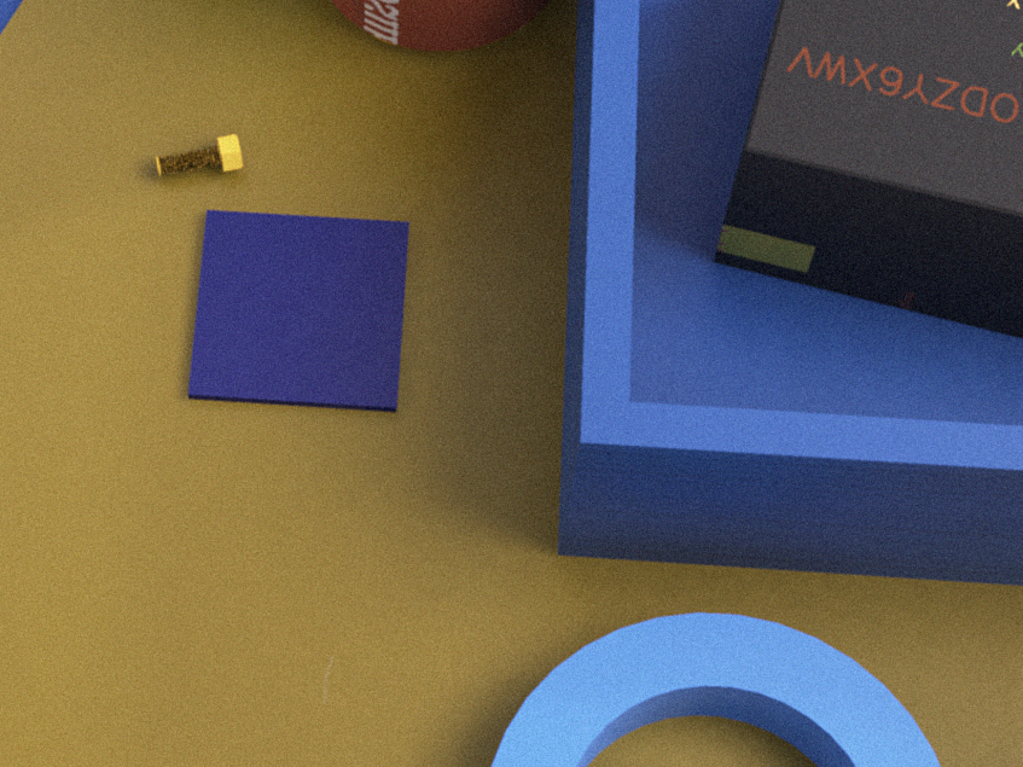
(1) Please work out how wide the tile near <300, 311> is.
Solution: 2.2 inches.
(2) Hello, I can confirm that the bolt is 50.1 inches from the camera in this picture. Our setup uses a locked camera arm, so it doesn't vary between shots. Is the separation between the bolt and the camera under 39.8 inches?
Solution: No.
